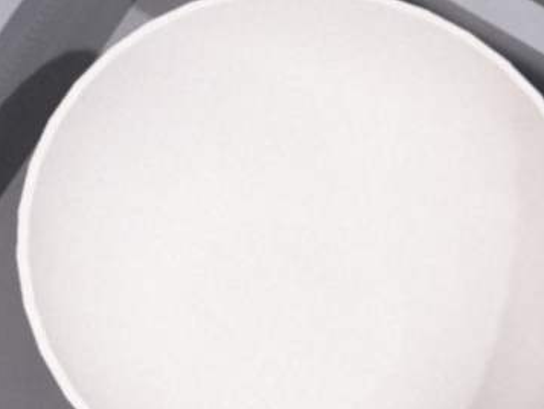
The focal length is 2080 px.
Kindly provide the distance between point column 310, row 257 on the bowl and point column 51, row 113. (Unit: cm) 12.6 centimetres
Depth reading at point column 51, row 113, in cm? 78.8 centimetres
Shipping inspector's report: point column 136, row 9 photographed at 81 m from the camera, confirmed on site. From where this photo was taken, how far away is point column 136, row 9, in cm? 81 m can't be right. It looks like about 80.9 centimetres.
